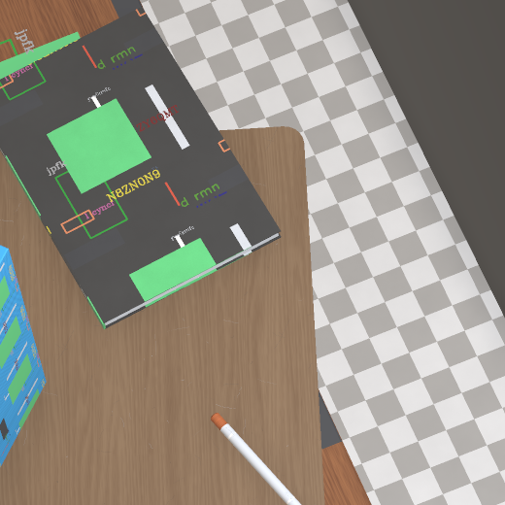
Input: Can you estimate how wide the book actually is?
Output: 0.17m
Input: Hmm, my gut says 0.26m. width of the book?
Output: 0.17m
